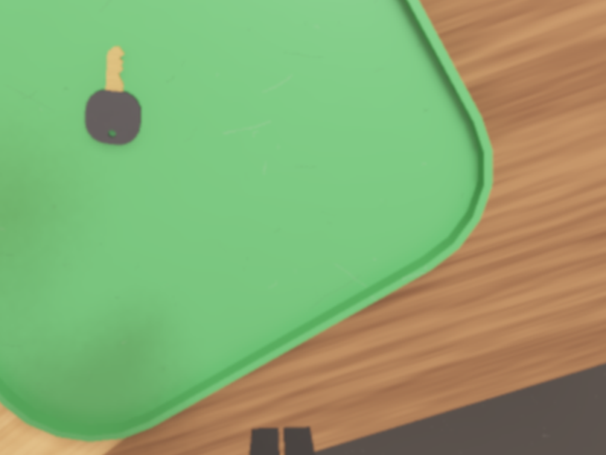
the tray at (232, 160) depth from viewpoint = 37 centimeters
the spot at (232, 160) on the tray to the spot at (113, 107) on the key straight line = 7 centimeters
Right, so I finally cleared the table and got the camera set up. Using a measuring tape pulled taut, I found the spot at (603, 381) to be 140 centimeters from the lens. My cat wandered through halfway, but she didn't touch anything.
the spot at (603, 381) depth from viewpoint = 140 centimeters
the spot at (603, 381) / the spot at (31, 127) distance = 128 centimeters
